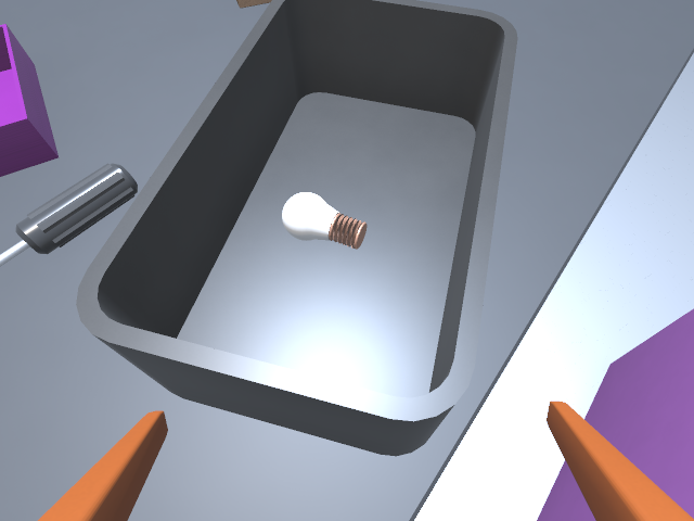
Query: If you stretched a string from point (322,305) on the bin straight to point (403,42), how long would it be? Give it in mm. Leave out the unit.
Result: 179
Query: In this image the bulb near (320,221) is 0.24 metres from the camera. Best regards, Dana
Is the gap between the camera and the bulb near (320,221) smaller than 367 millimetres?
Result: Yes.
